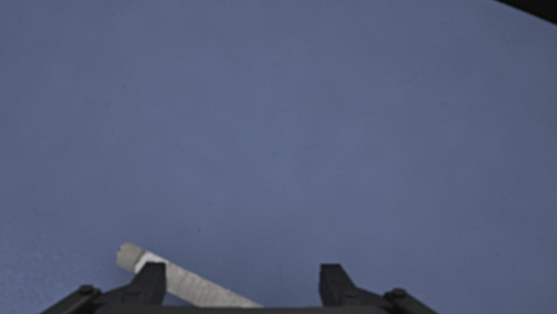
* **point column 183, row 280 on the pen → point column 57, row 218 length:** 6.9 cm.
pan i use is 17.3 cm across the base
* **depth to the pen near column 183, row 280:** 17.1 cm.
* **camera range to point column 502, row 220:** 20.1 cm.
